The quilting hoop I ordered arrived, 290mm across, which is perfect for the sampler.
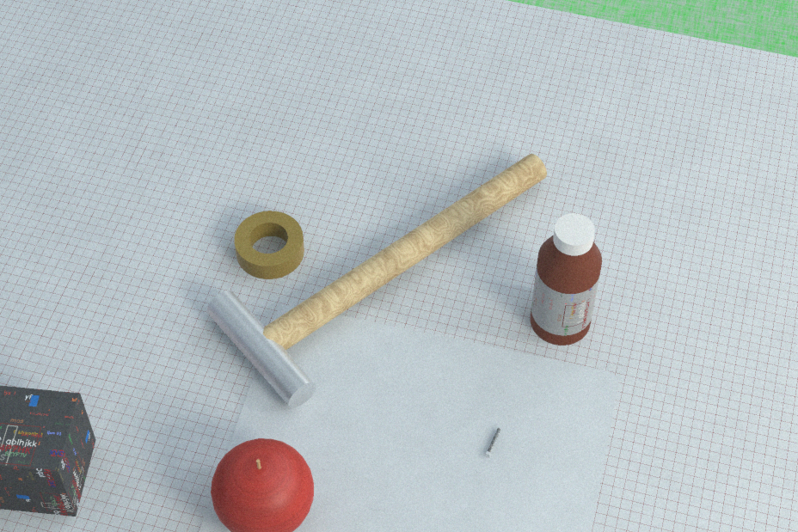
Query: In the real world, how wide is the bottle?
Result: 48mm.
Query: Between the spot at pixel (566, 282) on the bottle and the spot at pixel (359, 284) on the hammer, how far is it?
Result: 175mm.
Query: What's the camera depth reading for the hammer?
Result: 1199mm.
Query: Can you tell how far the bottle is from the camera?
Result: 1124mm.
